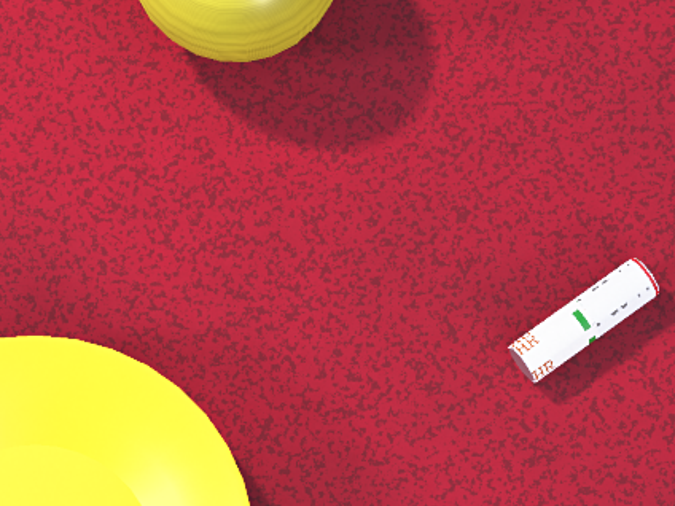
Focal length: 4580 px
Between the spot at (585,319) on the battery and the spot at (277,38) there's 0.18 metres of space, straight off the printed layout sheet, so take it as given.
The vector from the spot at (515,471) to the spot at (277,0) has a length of 0.23 metres.
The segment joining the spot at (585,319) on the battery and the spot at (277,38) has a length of 0.18 metres.
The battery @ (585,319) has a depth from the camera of 1.97 metres.
